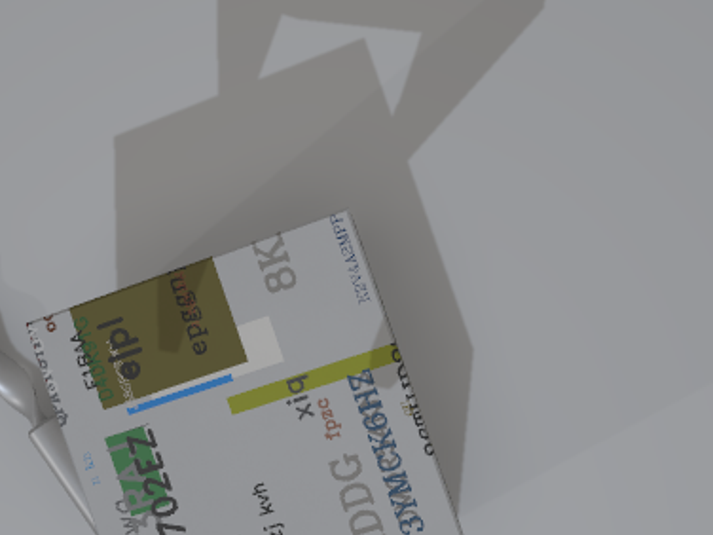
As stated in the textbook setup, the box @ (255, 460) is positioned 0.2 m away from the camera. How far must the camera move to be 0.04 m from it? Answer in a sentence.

That comes to 0.16 m.

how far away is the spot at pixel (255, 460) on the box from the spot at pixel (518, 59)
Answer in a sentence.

It comes to 0.17 m.

